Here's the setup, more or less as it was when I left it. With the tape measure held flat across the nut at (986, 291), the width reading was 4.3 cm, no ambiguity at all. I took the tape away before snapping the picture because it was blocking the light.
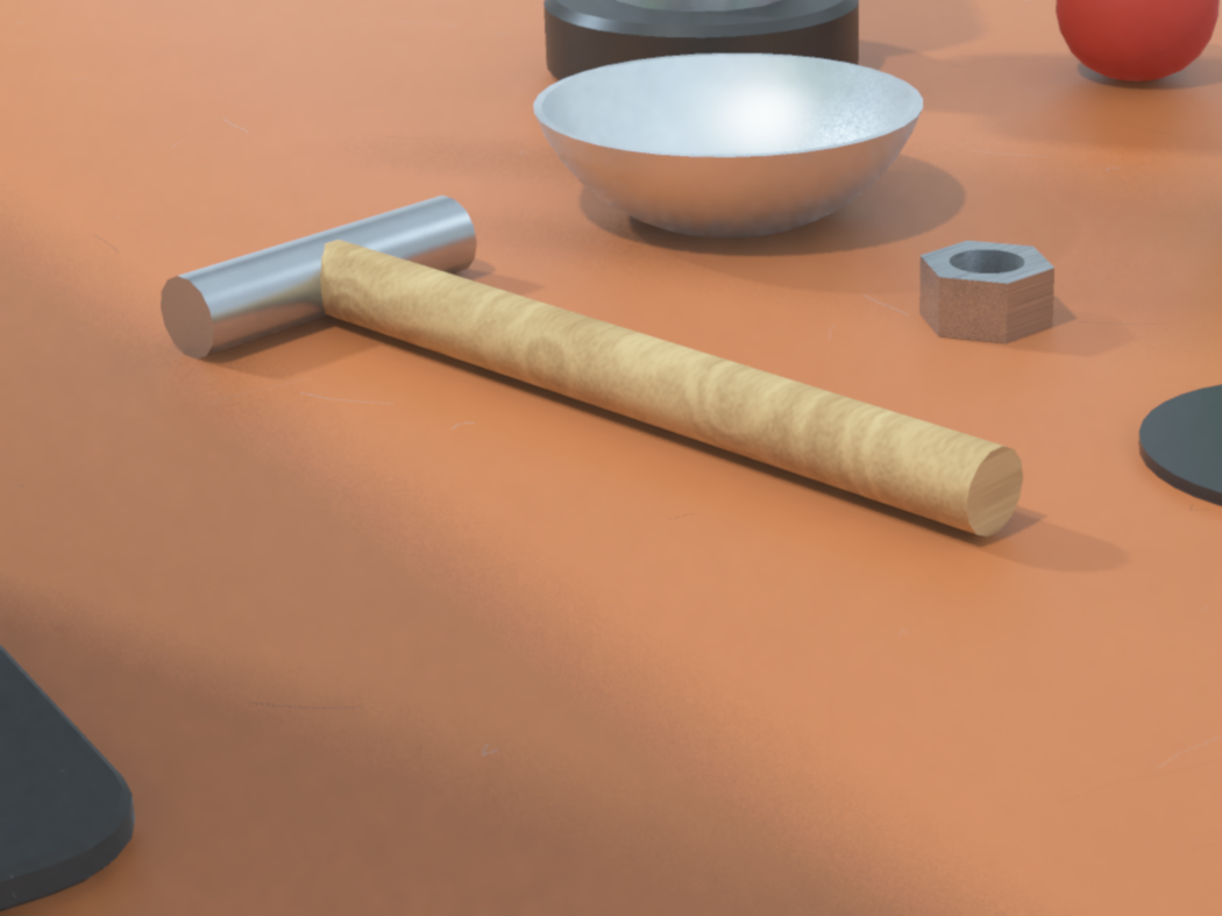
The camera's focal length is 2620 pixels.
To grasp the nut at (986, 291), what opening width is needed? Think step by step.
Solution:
Real span = 4.3 cm (given)
Answer: 4.3 cm
